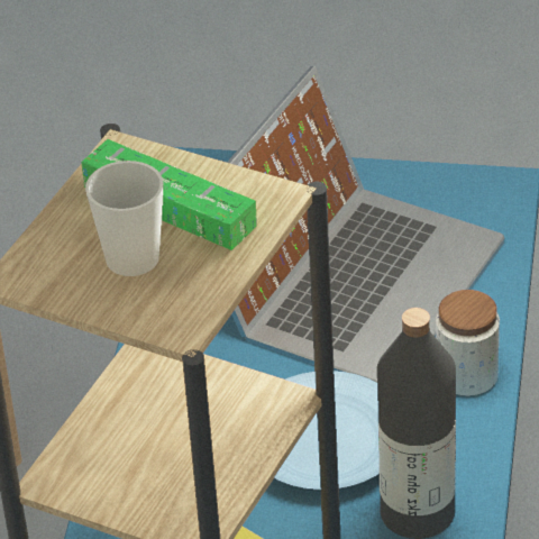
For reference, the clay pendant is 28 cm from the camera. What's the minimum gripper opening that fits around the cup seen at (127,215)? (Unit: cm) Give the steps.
Depth ≈ 229.6 cm
Edge pixels: (93, 218), (161, 218)
Size in pixels = 161 − 93 = 68 px
Focal length ≈ 2460 px
True size = depth × size in pixels ÷ focal length = 229.6 × 68 ÷ 2460 = 6.3 cm
